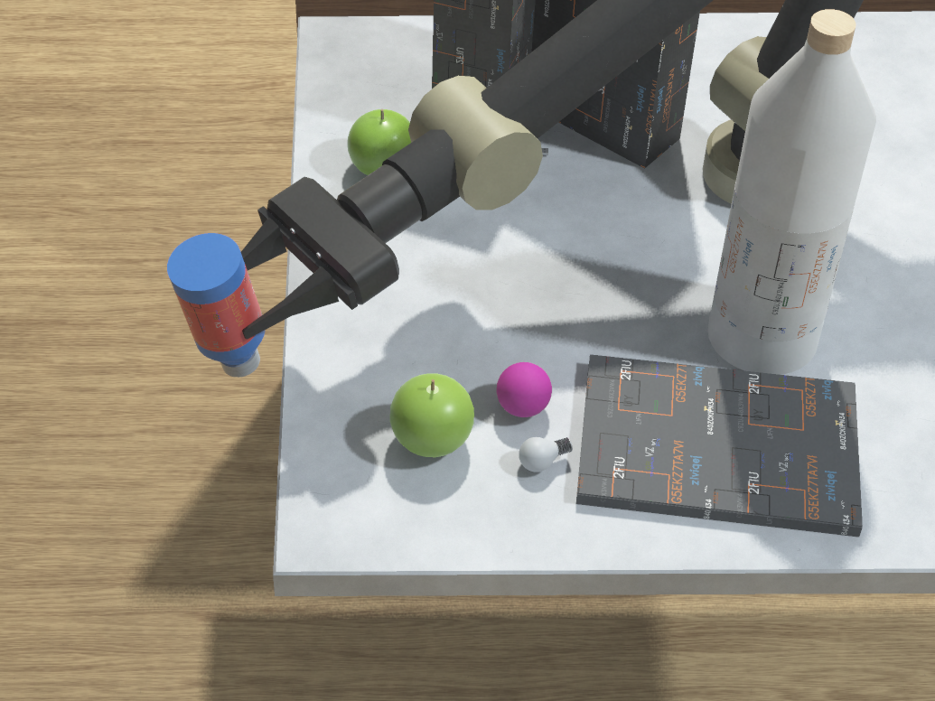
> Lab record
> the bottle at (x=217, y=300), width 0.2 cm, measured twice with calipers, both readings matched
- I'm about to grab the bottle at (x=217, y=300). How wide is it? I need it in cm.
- That 0.2 cm doesn't fit this picture. I'd estimate 5 cm.
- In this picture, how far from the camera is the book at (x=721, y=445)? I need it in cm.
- 131 cm.
